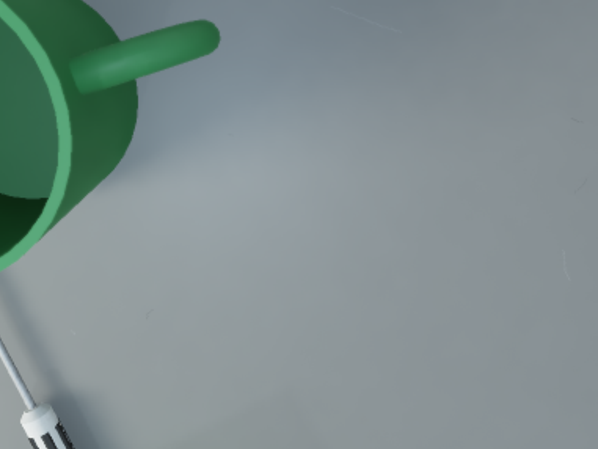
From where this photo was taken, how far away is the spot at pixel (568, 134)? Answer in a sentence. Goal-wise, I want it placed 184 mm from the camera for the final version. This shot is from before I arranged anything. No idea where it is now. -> Relative to the camera, the spot at pixel (568, 134) sits at a depth of 262 mm.
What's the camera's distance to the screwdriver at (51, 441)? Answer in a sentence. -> The depth of the screwdriver at (51, 441) is 272 mm.
